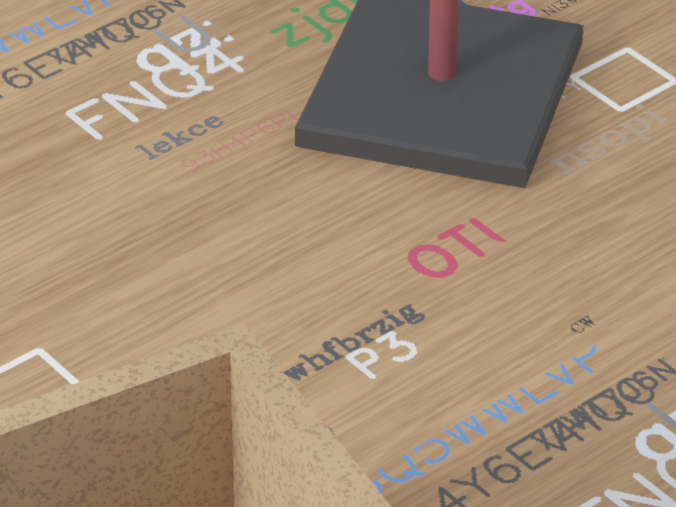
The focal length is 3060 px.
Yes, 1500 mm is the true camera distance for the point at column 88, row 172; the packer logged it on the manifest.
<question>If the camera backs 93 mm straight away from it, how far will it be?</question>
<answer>1593 mm.</answer>
